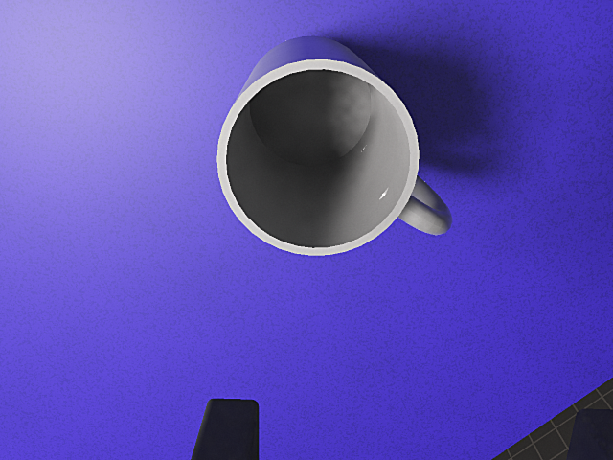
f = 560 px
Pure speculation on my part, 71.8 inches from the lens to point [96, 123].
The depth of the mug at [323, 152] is 11.7 inches.
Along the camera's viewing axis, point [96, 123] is 11.5 inches out.
